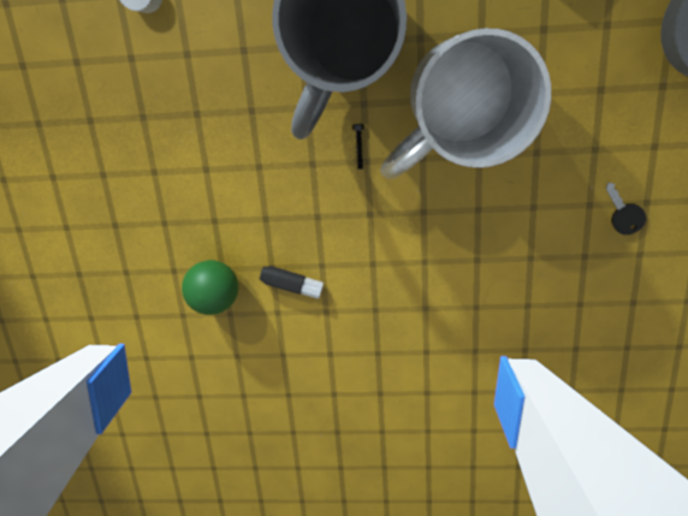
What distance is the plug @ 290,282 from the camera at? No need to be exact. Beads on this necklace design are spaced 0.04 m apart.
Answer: 0.4 m
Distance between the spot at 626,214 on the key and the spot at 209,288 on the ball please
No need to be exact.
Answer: 0.31 m
